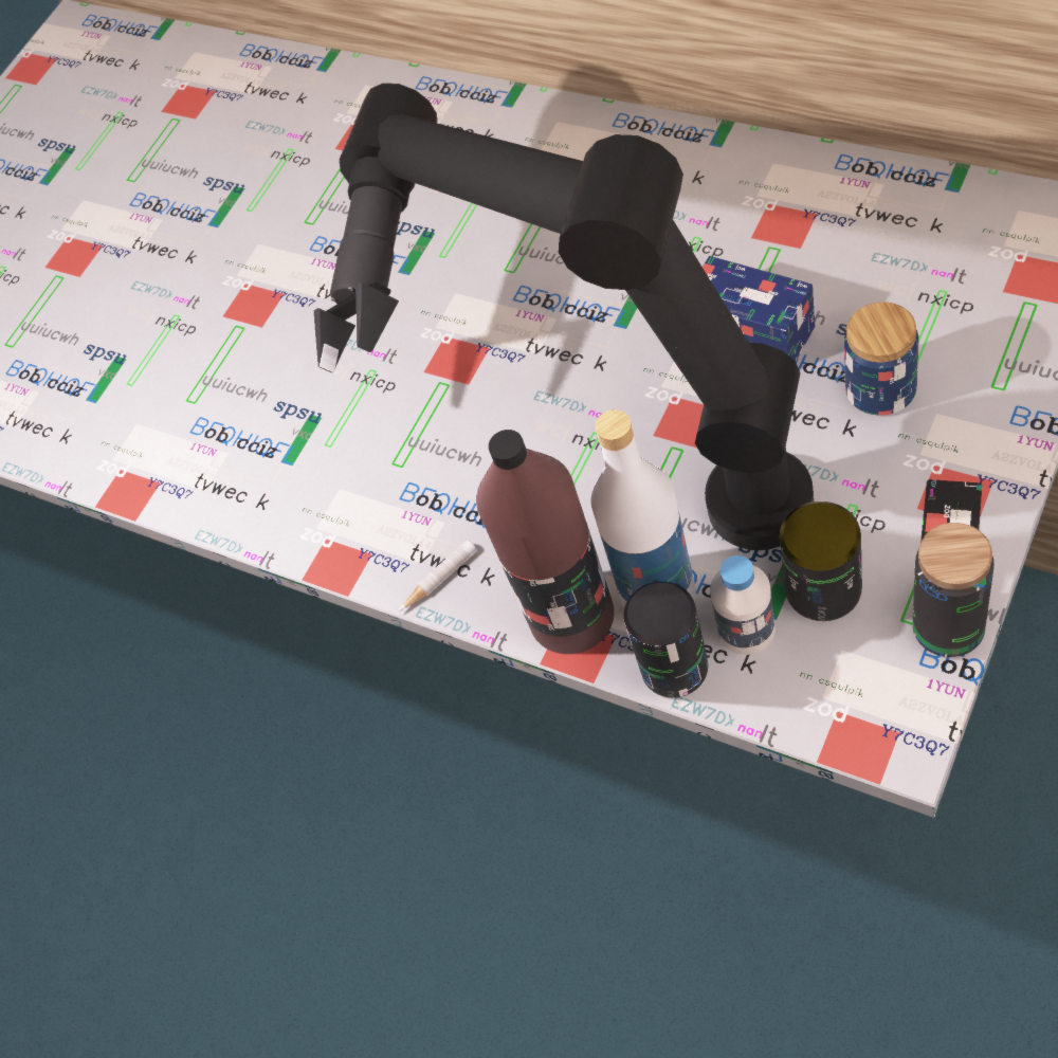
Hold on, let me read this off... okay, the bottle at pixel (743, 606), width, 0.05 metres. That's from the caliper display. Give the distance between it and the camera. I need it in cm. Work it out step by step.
Physical size ≈ 5.0 cm (given)
Opposite edges: (713, 610), (771, 600)
Apparent size = √((771 − 713)² + (610 − 600)²) = 59 px
Focal length ≈ 1450 px
Distance = focal length × physical size ÷ apparent size = 1450 × 5.0 ÷ 59 = 122.9 cm
